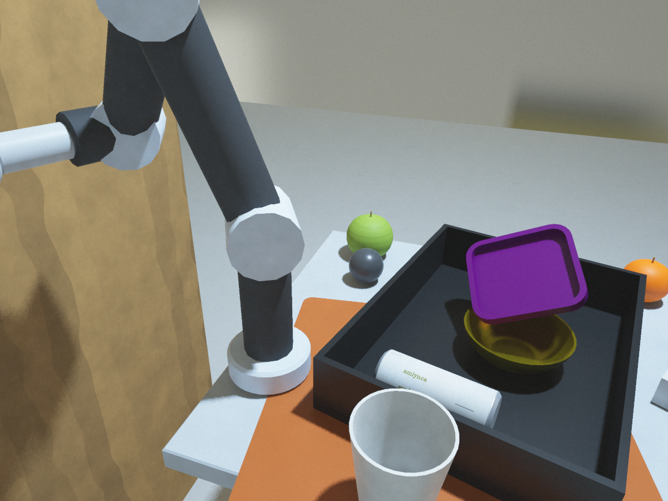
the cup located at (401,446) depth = 47 centimeters
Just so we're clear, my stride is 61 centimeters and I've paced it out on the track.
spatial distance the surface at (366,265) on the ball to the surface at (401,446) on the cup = 34 centimeters
